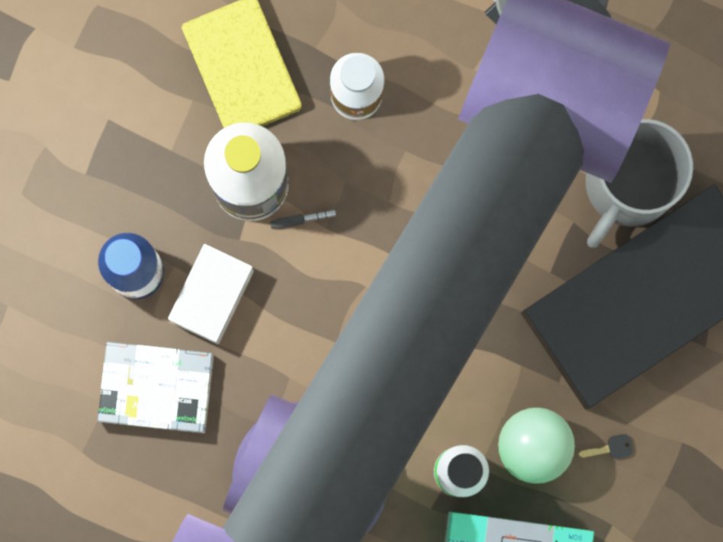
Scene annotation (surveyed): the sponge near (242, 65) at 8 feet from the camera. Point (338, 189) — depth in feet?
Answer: 8
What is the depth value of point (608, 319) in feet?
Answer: 8
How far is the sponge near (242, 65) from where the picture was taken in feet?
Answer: 8
